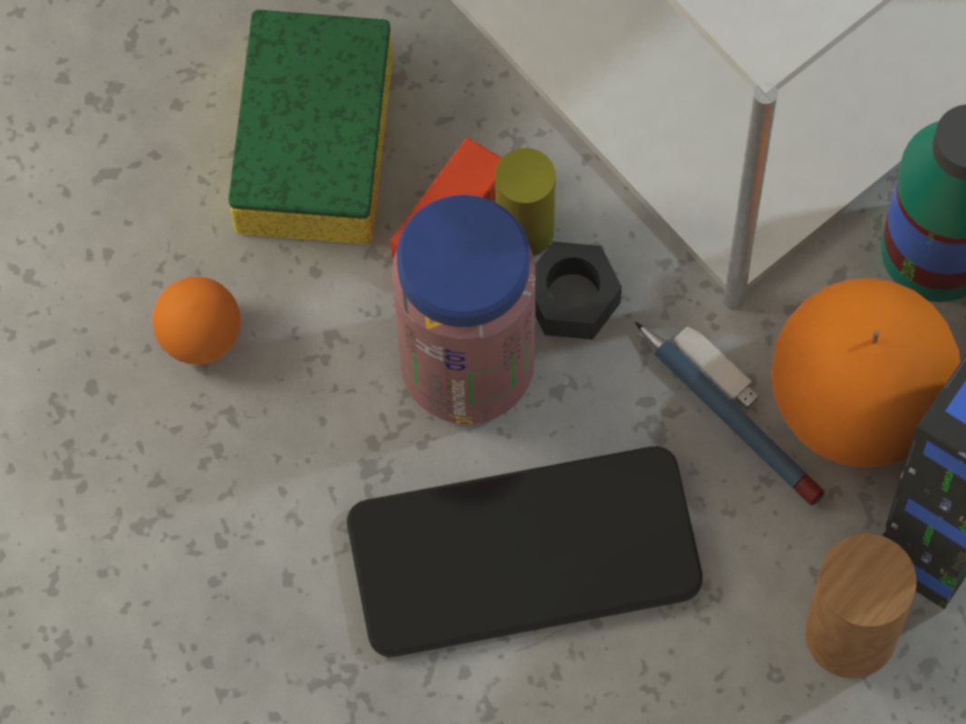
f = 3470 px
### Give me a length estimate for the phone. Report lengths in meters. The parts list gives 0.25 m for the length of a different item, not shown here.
0.15 m.

